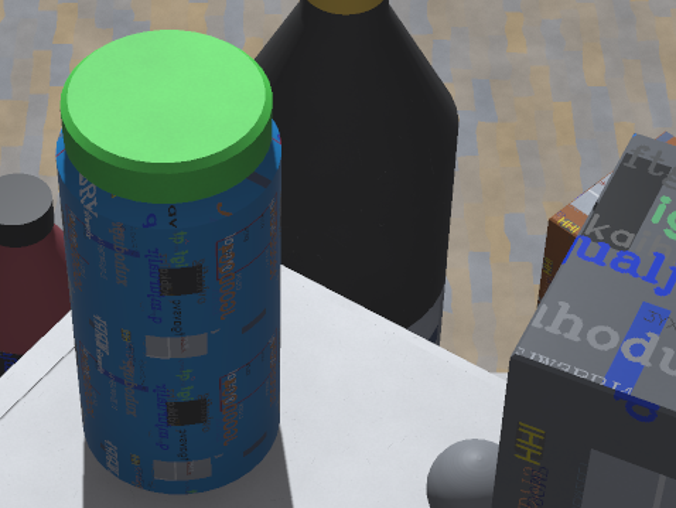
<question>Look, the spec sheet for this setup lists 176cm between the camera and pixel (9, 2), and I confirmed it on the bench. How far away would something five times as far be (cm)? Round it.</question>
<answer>880cm</answer>
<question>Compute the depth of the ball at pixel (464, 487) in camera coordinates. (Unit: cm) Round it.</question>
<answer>51cm</answer>
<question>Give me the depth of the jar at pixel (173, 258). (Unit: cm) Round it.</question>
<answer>47cm</answer>
